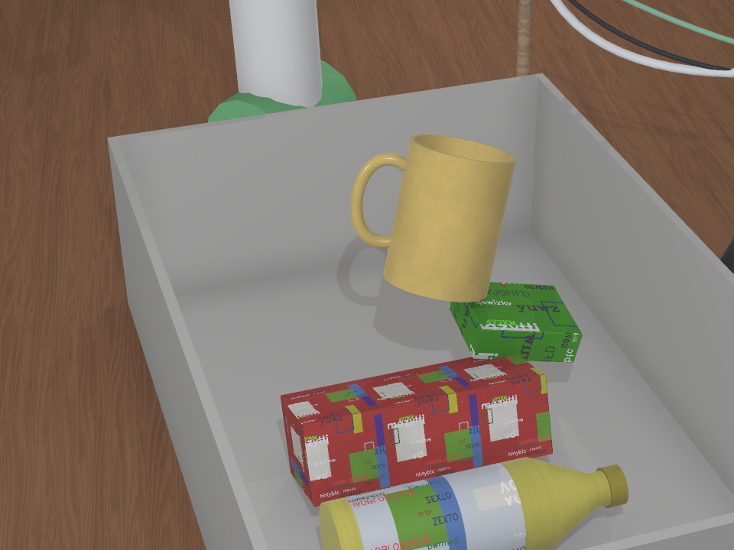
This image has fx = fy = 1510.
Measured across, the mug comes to 4.7 inches.
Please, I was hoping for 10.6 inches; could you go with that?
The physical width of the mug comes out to 4.7 inches.
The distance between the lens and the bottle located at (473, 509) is 41.1 inches.
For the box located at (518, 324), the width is 3.8 inches.
